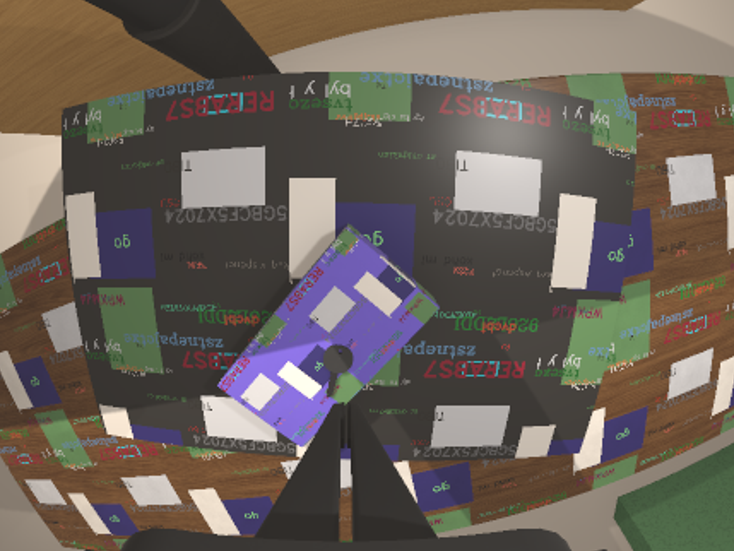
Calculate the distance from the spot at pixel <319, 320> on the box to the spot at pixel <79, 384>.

~33.8 cm

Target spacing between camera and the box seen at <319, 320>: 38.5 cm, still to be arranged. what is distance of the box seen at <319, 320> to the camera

~35.2 cm

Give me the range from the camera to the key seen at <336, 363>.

~35.7 cm

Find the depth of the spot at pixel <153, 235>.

~37.3 cm

